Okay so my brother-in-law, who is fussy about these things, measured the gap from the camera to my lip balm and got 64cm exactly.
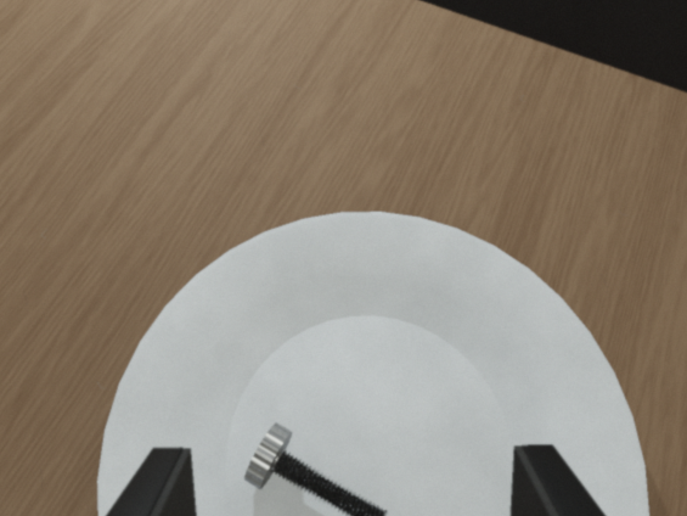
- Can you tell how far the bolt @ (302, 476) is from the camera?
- Looks like 21cm.
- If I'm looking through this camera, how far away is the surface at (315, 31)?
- Estimated at 33cm.
